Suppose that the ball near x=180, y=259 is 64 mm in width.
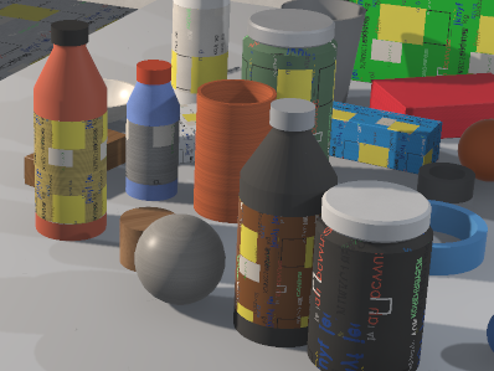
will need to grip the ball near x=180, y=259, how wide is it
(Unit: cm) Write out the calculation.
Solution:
Physical span ≈ 6.4 cm (from the question)
So the width is 6.4 cm.
